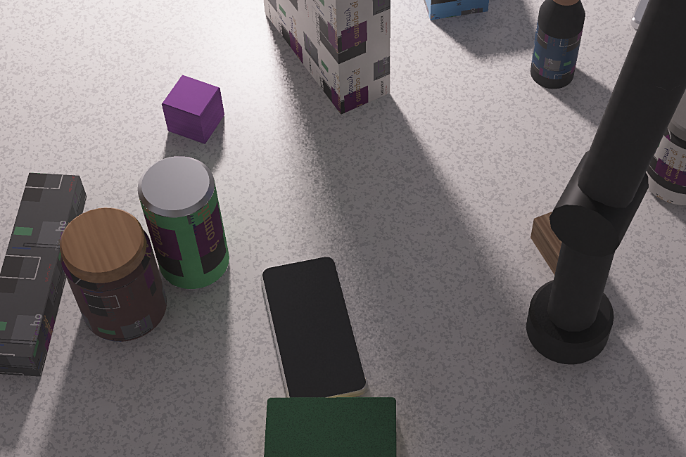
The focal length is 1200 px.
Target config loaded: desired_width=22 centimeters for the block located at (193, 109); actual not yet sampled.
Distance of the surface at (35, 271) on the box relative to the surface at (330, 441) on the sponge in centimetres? approx. 31.9 centimetres
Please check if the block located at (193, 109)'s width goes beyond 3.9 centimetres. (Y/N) Y
